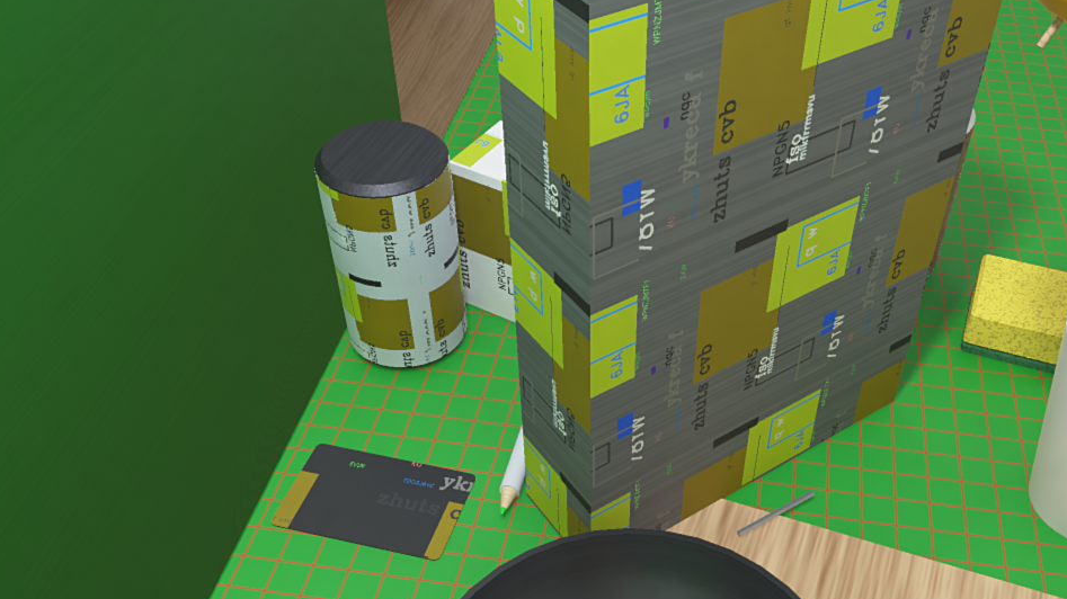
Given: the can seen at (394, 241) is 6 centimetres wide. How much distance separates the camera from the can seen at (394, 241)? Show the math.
Actual span: about 6.0 cm (your figure)
Opposite edges: (332, 256), (457, 231)
Span in the image = sqrt((457 - 332)^2 + (256 - 231)^2) = 127 px
Focal length: about 1090 px
Depth = focal length * actual span / span in the image = 1090 * 6.0 / 127 = 51.5 cm
